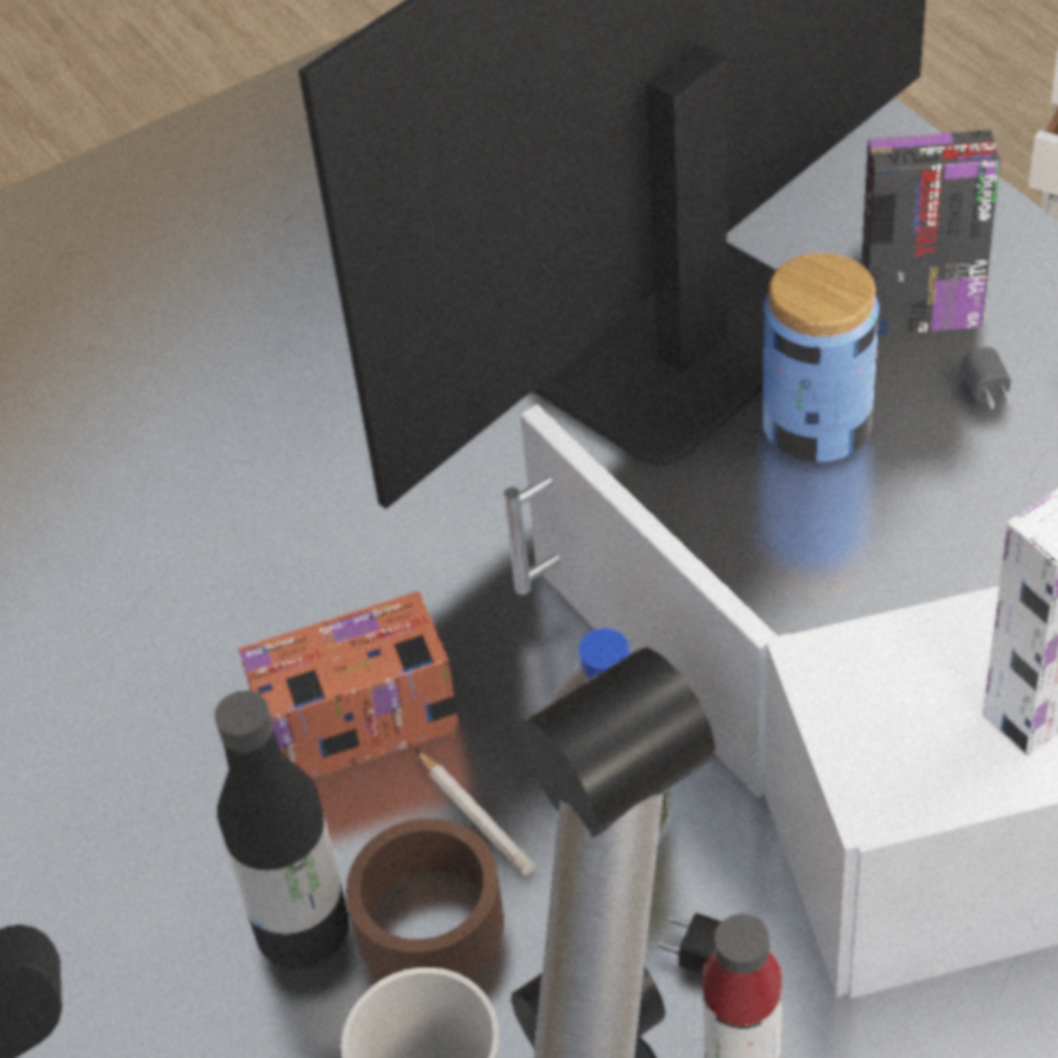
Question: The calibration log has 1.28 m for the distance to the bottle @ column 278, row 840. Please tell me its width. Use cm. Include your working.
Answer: Depth: about 128.0 cm (from the question)
Opposite edges: (224, 841), (324, 815)
Size in pixels = sqrt((324 - 224)^2 + (841 - 815)^2) = 103 px
Focal length: about 2210 px
Actual size = depth * size in pixels / focal length = 128.0 * 103 / 2210 = 6.0 cm
